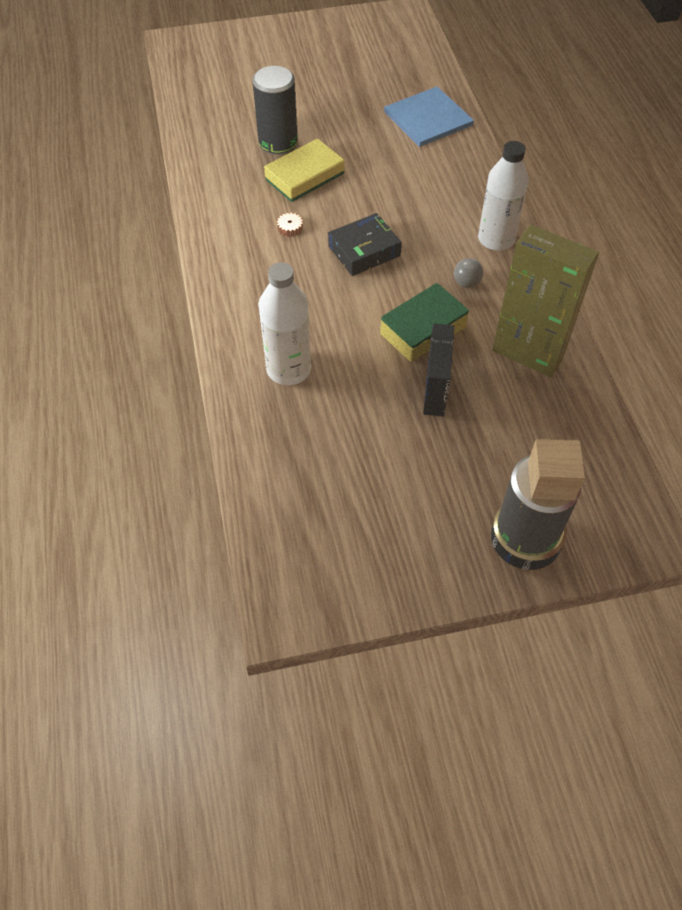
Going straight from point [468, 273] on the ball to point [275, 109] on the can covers 0.42 m.
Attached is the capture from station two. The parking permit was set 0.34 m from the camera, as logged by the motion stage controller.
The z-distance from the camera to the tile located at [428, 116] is 1.46 m.
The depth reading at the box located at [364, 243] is 1.27 m.
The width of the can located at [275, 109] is 0.06 m.
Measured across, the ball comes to 0.04 m.
